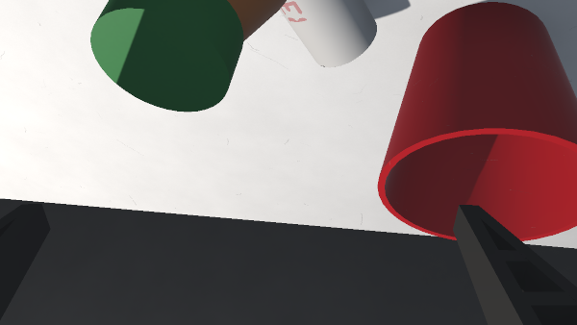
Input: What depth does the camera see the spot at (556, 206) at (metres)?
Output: 0.212 m
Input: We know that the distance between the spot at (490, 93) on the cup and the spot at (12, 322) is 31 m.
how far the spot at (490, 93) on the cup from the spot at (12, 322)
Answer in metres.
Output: Roughly 0.689 m. The 31 m figure must have the wrong number or unit.
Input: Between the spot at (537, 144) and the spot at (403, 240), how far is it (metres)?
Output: 0.404 m
